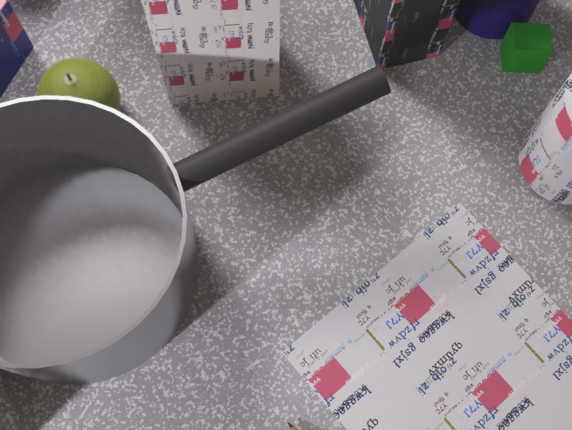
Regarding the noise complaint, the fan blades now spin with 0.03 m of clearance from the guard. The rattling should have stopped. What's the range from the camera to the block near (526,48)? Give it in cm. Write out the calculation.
True span ≈ 4.9 cm
Edge pixels: (500, 47), (551, 48)
Span in the image = sqrt((551 - 500)^2 + (48 - 47)^2) = 51 px
Focal length ≈ 740 px
Distance = focal length * true span / span in the image = 740 * 4.9 / 51 = 71.1 cm
